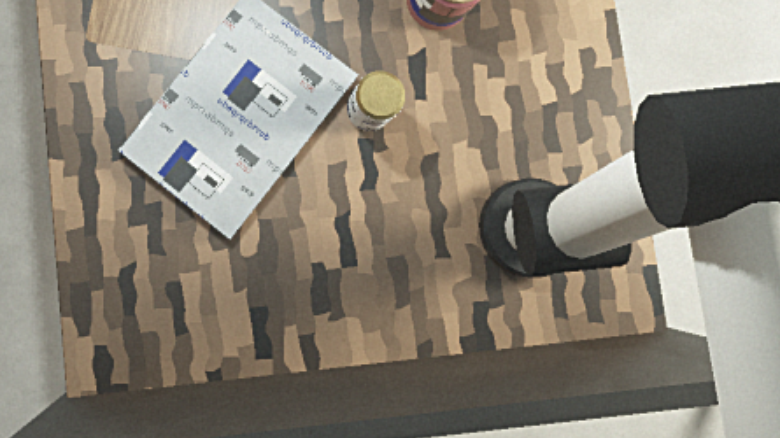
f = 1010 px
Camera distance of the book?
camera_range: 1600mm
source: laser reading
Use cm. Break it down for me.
Distance = 160.0 cm (your figure)
So the depth is 160.0 cm.
